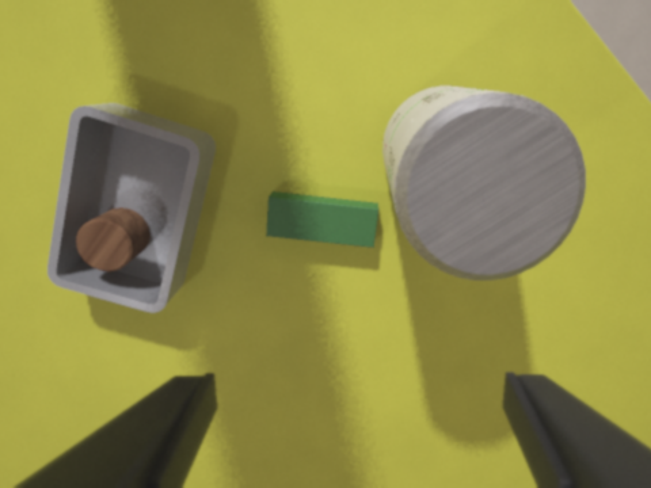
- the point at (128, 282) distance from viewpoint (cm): 31
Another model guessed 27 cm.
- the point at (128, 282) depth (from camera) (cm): 31
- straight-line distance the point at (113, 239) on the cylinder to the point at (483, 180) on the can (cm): 20
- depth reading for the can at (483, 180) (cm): 17
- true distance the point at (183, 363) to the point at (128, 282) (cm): 7
